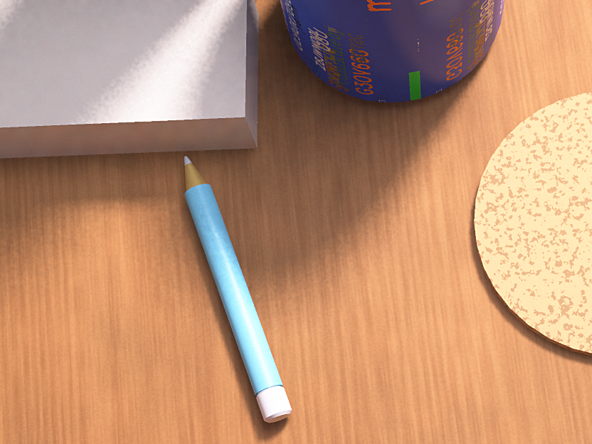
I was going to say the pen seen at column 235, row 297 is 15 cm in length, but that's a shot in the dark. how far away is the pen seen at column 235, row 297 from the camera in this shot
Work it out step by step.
True size ≈ 10.2 cm
Endpoints: (184, 156), (279, 420)
Size in pixels = sqrt((279 - 184)^2 + (420 - 156)^2) = 281 px
Focal length ≈ 1280 px
Distance = focal length * true size / size in pixels = 1280 * 10.2 / 281 = 46.5 cm
